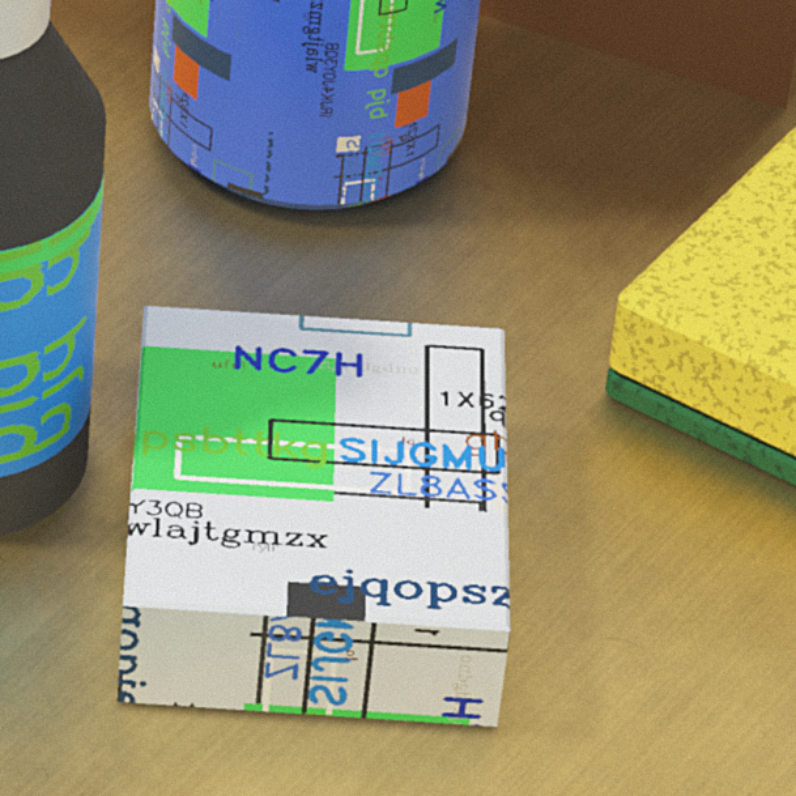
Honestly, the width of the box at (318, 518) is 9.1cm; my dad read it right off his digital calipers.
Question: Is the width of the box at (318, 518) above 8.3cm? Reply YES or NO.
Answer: YES

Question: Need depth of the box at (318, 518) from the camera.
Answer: about 113.8cm

